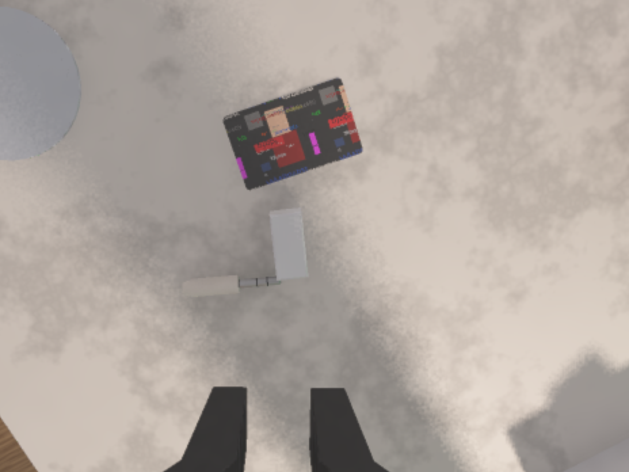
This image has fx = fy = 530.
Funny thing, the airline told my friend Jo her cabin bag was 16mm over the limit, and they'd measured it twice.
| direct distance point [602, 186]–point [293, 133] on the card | 222mm |
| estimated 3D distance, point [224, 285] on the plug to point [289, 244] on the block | 56mm |
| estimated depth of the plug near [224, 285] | 372mm |
